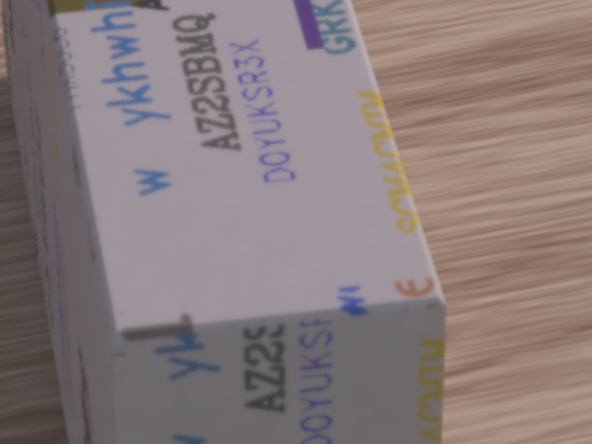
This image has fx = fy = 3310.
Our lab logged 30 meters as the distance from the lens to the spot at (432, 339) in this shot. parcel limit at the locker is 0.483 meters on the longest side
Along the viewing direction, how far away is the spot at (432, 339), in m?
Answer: About 0.395 meters, going by the photo. Is 30 meters a typo?
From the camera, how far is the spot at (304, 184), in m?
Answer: about 0.408 meters
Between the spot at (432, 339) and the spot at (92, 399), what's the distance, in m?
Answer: about 0.059 meters
